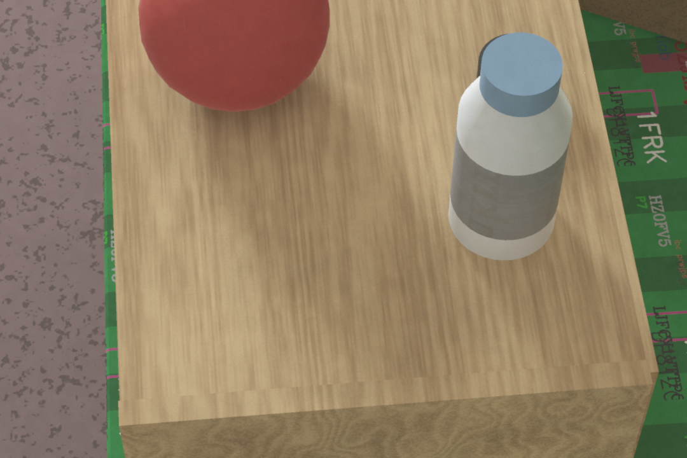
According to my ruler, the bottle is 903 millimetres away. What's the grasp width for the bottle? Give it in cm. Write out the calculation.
Depth = 90.3 cm, as given
Opposite edges: (455, 139), (567, 152)
Apparent span = sqrt((567 - 455)^2 + (152 - 139)^2) = 113 px
Focal length ≈ 1890 px
Real span = depth * apparent span / focal length = 90.3 * 113 / 1890 = 5.4 cm
